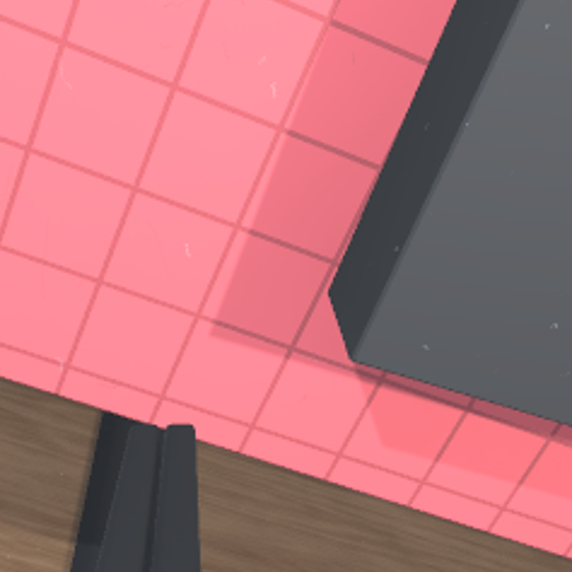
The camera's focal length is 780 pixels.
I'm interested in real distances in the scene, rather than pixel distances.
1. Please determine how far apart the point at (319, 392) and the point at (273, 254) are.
50 mm.
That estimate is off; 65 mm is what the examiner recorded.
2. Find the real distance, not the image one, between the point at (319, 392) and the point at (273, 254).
65 mm.
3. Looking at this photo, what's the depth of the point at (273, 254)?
296 mm.
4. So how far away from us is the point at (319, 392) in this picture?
325 mm.
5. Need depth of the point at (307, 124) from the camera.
275 mm.
